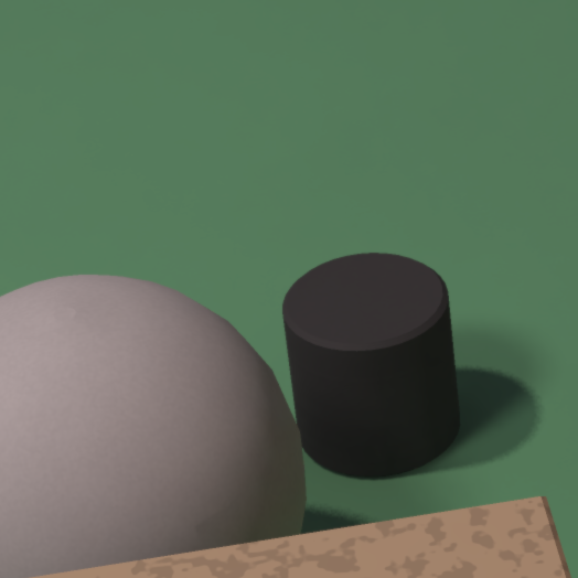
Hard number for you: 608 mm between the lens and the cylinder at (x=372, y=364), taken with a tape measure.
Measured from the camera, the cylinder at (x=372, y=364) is 608 mm away.
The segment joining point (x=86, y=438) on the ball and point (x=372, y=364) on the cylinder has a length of 81 mm.
